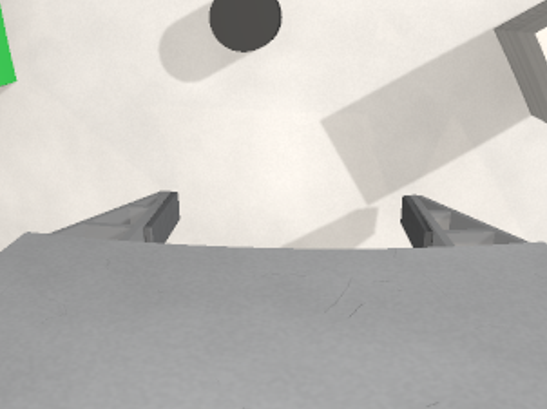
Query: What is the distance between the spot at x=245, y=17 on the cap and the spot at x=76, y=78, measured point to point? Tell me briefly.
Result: Roughly 66 mm in a straight line.
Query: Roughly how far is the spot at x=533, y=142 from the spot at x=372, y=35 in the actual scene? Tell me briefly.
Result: Roughly 68 mm.
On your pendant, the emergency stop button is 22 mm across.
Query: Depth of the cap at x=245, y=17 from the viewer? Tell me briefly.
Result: The depth is 130 mm.
